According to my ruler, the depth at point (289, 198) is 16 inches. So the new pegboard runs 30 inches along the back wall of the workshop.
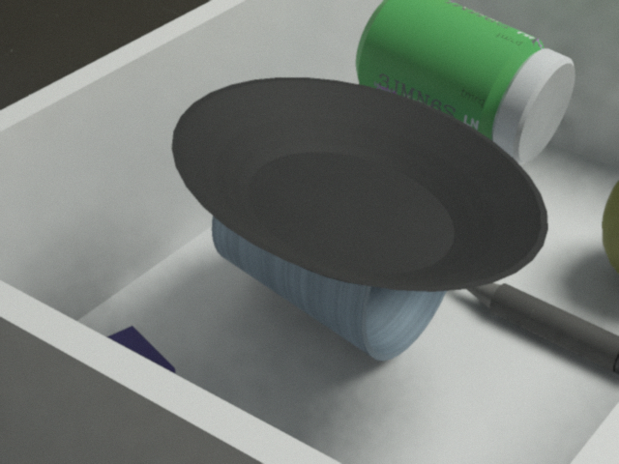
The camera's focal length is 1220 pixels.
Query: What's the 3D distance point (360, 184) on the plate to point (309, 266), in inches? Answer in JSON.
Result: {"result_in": 3.1}
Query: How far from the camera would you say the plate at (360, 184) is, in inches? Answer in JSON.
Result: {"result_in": 16.7}
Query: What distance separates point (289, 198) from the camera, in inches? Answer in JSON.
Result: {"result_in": 16}
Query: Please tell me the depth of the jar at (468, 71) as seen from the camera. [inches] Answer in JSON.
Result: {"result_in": 18.7}
